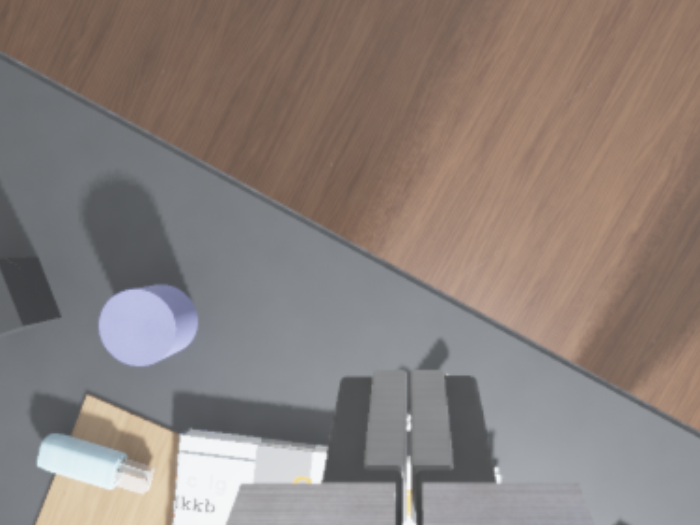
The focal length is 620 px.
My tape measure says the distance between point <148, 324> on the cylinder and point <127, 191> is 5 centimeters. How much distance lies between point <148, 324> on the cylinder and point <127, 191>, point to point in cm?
5 centimeters
